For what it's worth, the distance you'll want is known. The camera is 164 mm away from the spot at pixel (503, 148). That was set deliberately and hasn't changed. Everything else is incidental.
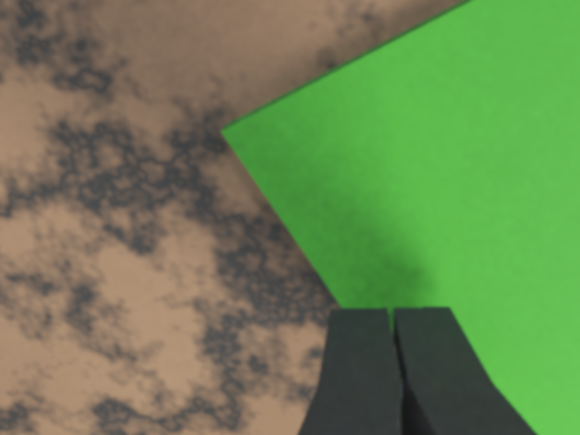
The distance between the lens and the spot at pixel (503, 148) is 164 mm.
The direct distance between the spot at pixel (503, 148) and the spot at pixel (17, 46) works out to 101 mm.
